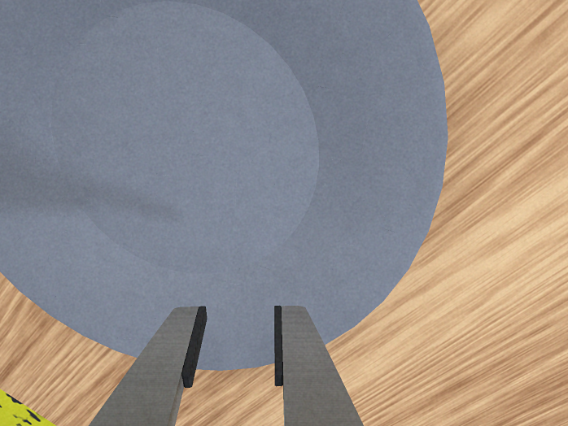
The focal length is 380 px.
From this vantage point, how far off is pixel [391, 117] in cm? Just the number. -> 11.6
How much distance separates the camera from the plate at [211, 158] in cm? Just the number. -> 13.9
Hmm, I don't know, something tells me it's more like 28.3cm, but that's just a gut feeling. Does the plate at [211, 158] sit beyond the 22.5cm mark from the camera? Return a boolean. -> False
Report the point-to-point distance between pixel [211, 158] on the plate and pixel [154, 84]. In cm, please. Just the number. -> 3.2
